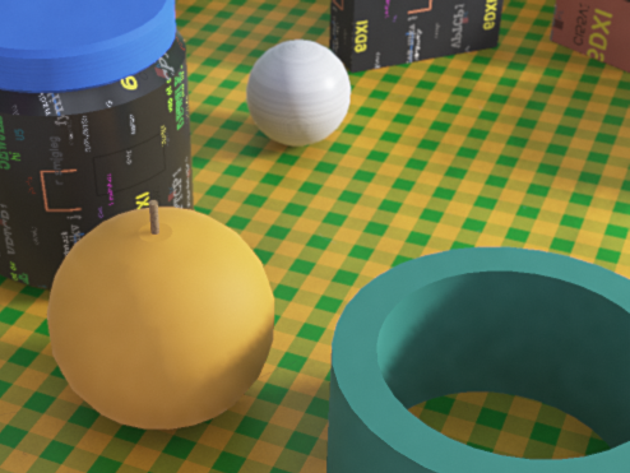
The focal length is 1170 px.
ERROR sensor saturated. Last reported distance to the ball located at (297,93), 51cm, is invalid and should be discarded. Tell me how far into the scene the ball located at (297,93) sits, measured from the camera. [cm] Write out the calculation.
Physical span: about 4.2 cm
Edge pixels: (261, 130), (335, 56)
Span in the image = sqrt((335 - 261)^2 + (130 - 56)^2) = 105 px
Distance = focal length * physical span / span in the image = 1170 * 4.2 / 105 = 46.8 cm
